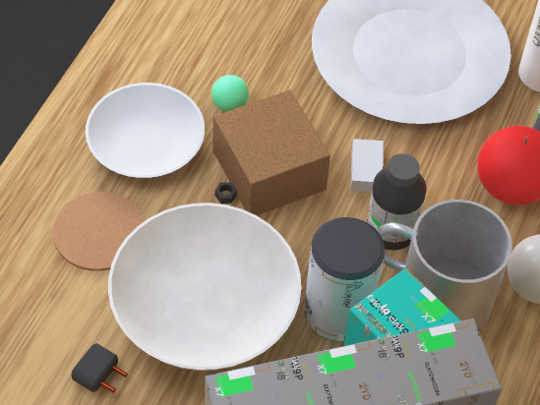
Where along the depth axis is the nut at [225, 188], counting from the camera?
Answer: 139.5 centimeters
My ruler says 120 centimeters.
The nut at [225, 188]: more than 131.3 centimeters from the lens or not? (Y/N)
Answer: N
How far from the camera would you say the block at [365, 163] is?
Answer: 120.6 centimeters
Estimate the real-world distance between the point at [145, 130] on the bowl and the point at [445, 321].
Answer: 38.2 centimeters
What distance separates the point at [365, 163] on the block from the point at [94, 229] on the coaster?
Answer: 24.4 centimeters
